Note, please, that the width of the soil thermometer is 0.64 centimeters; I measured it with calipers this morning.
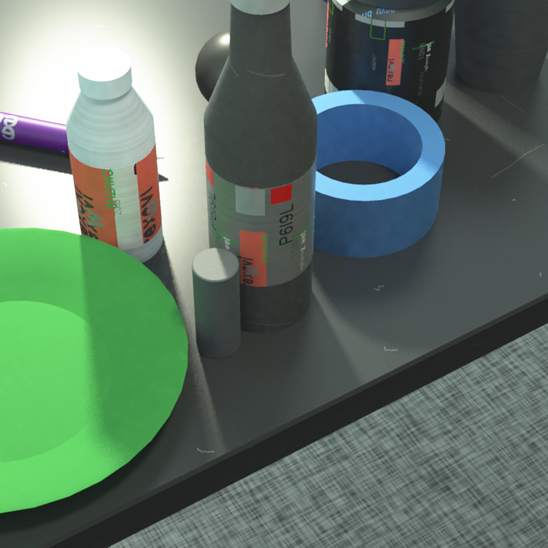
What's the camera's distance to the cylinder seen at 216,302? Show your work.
True size ~ 2.5 cm
Edge pixels: (194, 303), (239, 302)
Size in pixels = sqrt((239 - 194)**2 + (303 - 302)**2) = 45 px
Focal length ~ 1360 px
Distance = focal length * true size / size in pixels = 1360 * 2.5 / 45 = 75.6 cm
